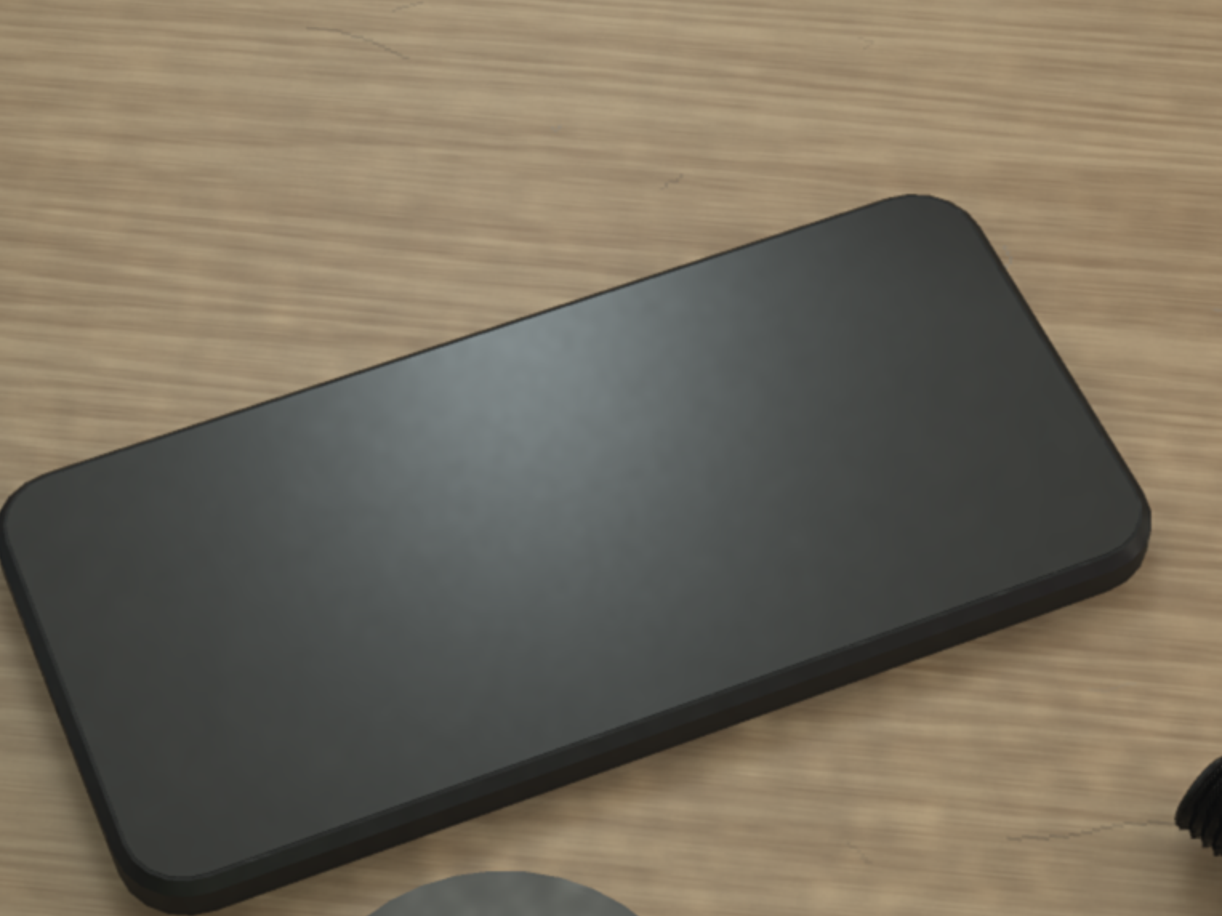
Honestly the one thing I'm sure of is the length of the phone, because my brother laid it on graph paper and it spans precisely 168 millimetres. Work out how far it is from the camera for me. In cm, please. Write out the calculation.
True span = 16.8 cm (from the question)
Edge pixels: (58, 718), (1061, 359)
Apparent span = √((1061 - 58)² + (718 - 359)²) = 1065 px
Focal length ≈ 3610 px
Depth = focal length · true span / apparent span = 3610 · 16.8 / 1065 = 56.9 cm
